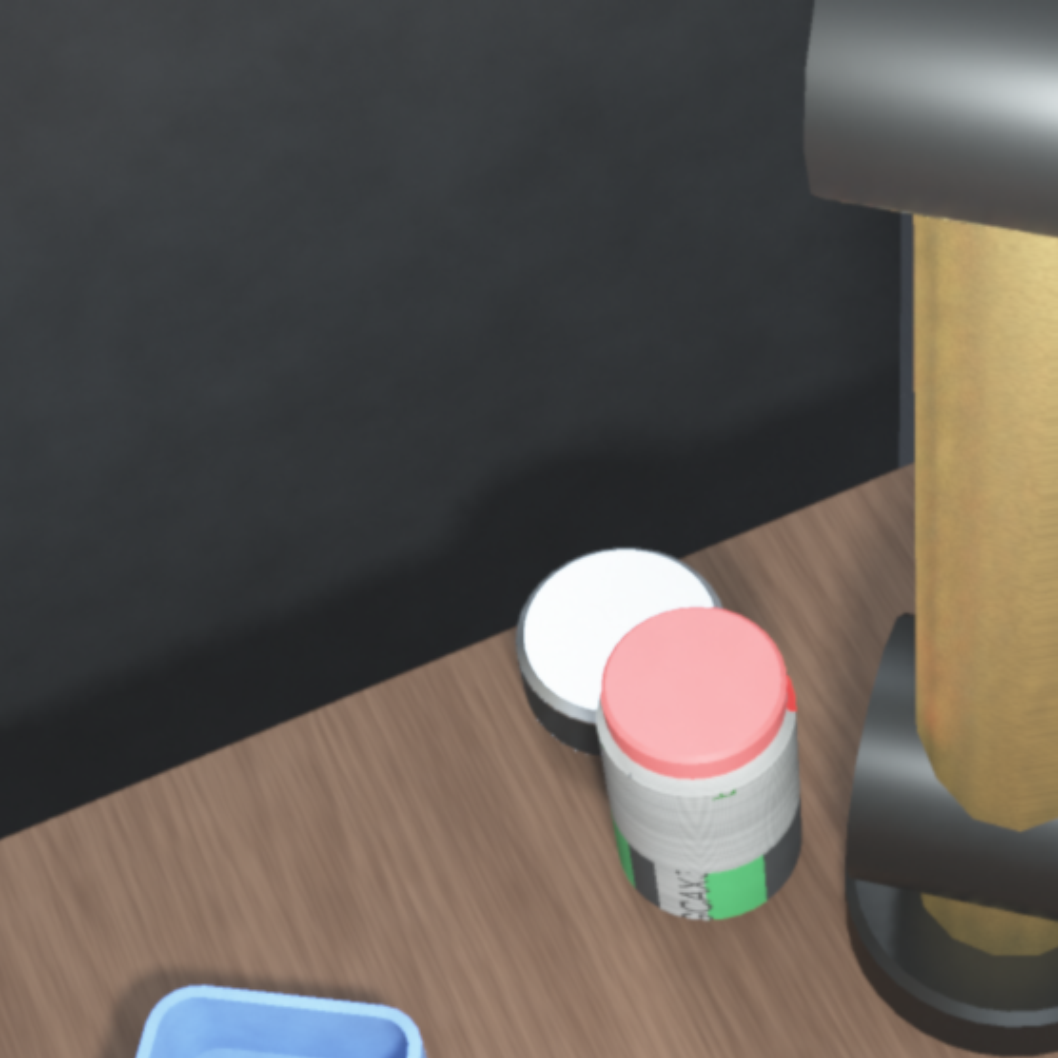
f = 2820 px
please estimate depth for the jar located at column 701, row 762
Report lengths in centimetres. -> ~99.7 cm
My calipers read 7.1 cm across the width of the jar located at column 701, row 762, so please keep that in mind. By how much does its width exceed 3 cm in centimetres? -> 4.1 cm
